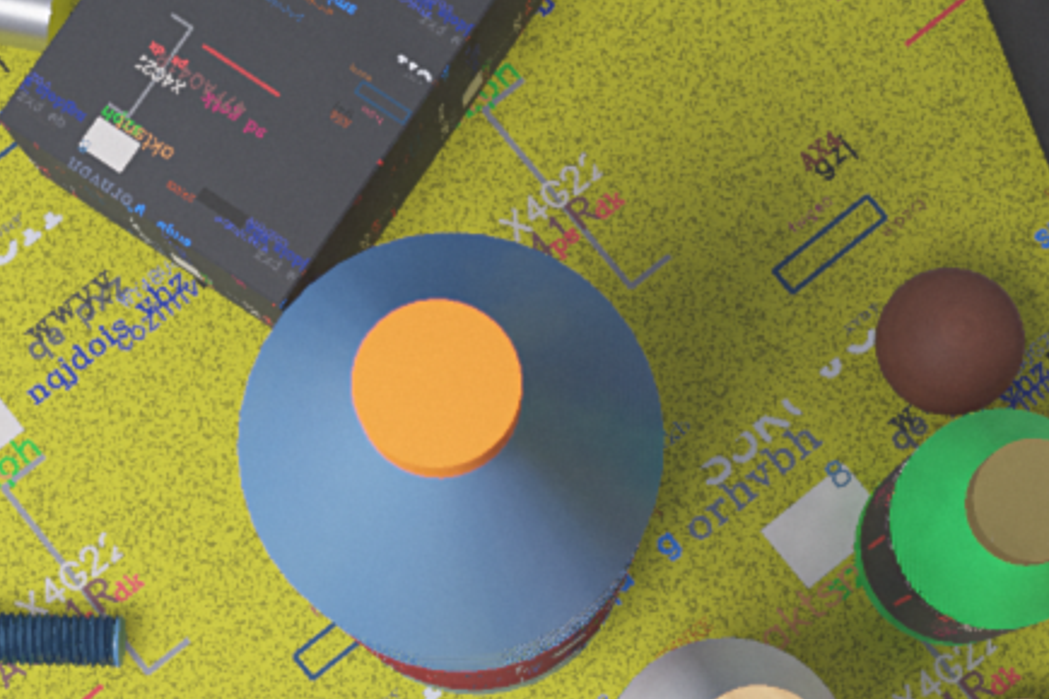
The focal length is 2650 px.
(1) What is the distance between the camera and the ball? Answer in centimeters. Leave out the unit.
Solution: 74.2
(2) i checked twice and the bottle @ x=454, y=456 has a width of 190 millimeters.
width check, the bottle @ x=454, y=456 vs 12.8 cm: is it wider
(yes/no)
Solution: yes
